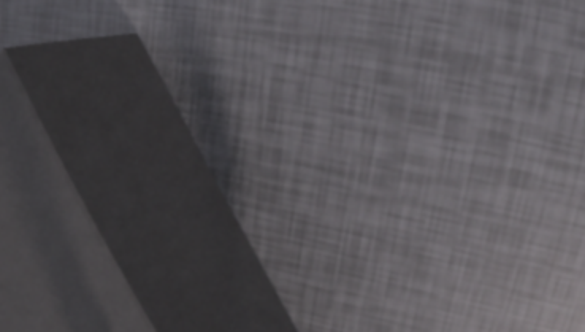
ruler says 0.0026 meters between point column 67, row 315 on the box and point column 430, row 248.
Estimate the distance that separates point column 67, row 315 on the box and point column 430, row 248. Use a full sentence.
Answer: Roughly 0.096 meters. The 0.0026 meters figure must have the wrong number or unit.
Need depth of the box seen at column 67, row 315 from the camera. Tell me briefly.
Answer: I'd estimate 0.134 meters.
